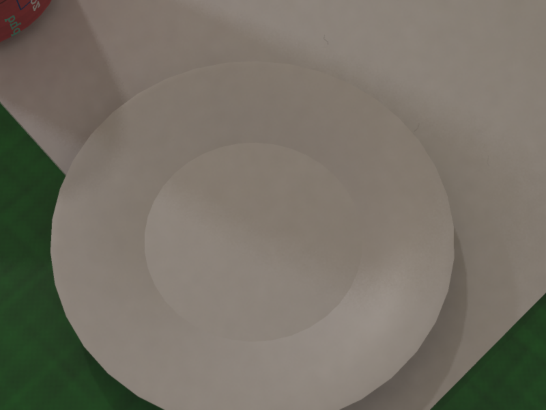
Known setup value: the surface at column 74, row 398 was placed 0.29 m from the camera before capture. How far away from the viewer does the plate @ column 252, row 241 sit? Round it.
Roughly 0.31 m
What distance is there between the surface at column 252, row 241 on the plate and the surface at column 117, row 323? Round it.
Roughly 0.06 m
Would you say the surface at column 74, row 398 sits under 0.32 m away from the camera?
Yes
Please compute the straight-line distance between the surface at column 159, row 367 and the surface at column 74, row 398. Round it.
Roughly 0.04 m
